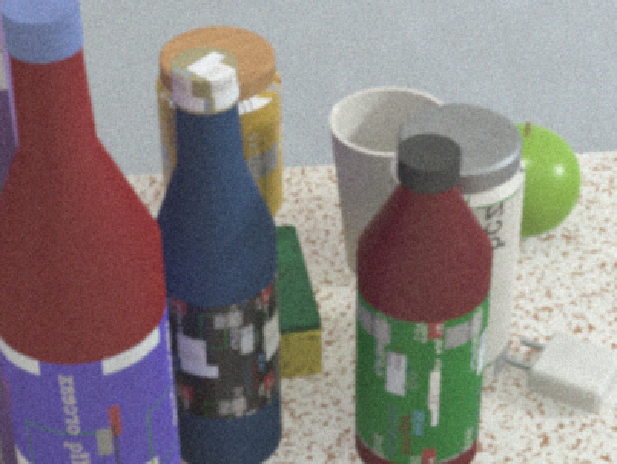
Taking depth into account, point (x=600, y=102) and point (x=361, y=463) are 657 mm apart.
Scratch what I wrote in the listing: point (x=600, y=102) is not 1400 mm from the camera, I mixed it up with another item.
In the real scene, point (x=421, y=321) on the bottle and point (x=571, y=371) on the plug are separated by 147 mm, point to point.
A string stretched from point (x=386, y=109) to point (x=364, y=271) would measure 206 mm.
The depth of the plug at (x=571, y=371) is 848 mm.
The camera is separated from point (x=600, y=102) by 1385 mm.
